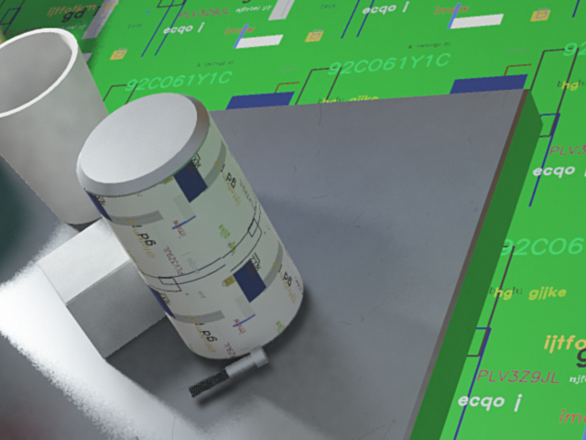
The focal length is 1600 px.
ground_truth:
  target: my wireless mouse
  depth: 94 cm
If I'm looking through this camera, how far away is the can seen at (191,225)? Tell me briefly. It's roughly 71.8 cm from the lens.
